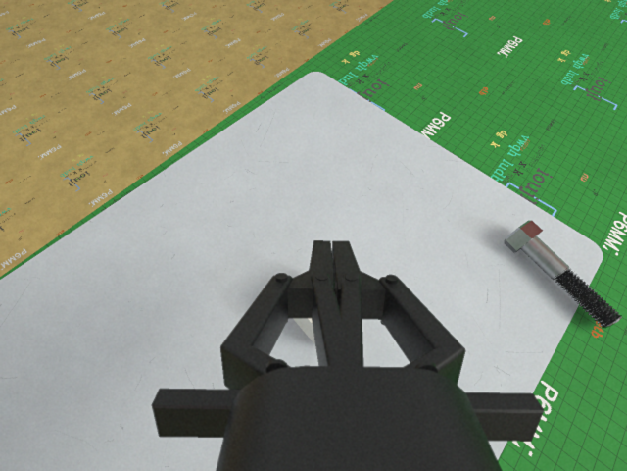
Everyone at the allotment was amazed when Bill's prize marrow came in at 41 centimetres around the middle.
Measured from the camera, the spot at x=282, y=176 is 33 centimetres away.
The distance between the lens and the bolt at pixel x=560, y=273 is 28 centimetres.
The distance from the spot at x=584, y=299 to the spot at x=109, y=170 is 163 centimetres.
